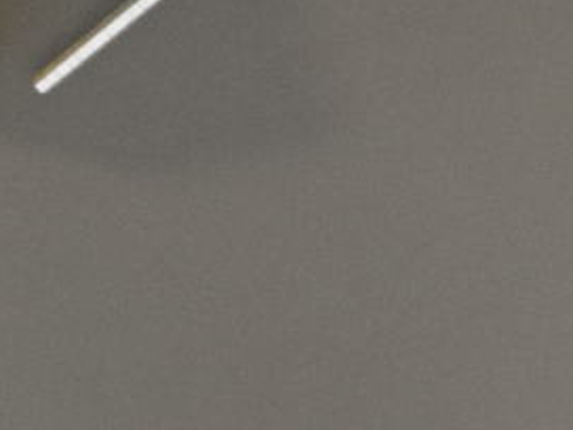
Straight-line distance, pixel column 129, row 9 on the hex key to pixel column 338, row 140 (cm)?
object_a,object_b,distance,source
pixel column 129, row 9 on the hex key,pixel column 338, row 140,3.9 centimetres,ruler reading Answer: 3.9 centimetres
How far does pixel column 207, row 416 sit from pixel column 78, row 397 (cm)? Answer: 2.6 centimetres
